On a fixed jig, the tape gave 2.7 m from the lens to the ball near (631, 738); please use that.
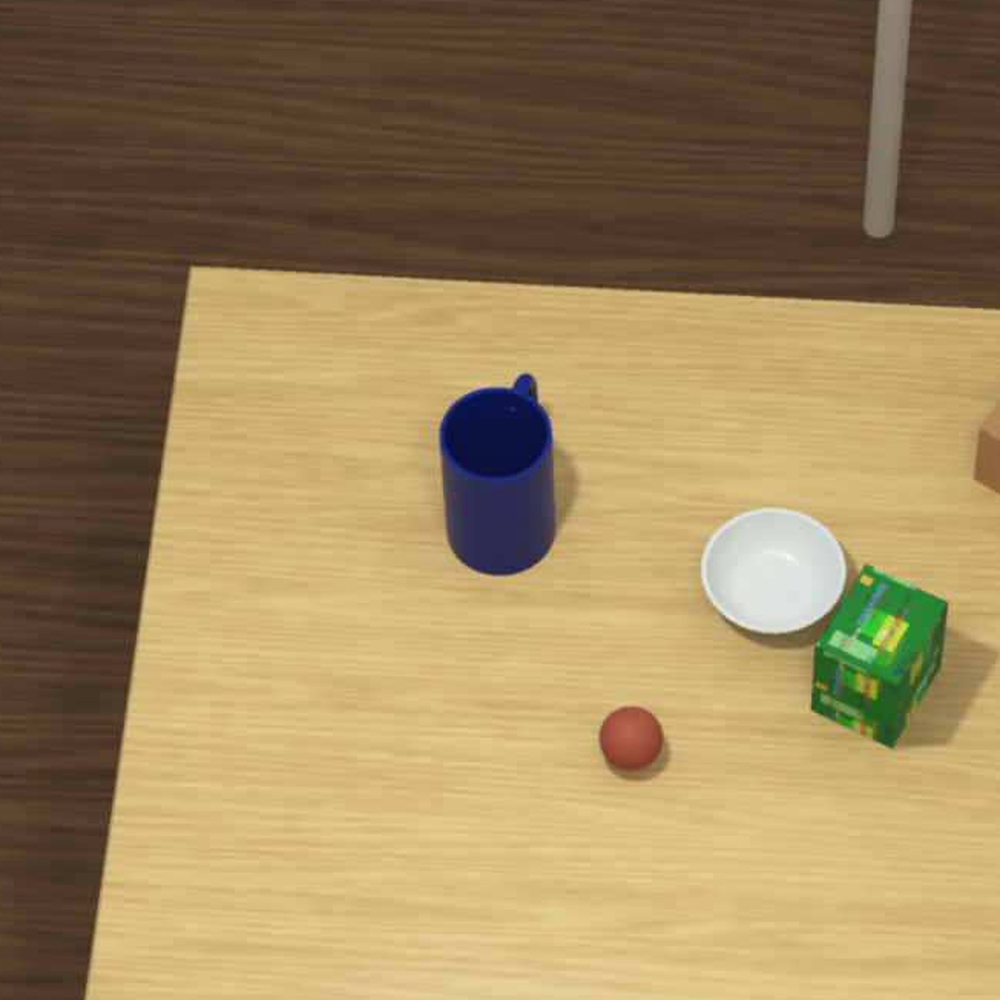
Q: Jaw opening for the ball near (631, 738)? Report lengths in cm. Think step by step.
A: Depth = 270.0 cm, as given
Edges: (600, 737), (663, 737)
Size in the image = 663 - 600 = 63 px
Focal length ≈ 4350 px
Physical size = depth × size in the image / focal length = 270.0 × 63 / 4350 = 3.9 cm
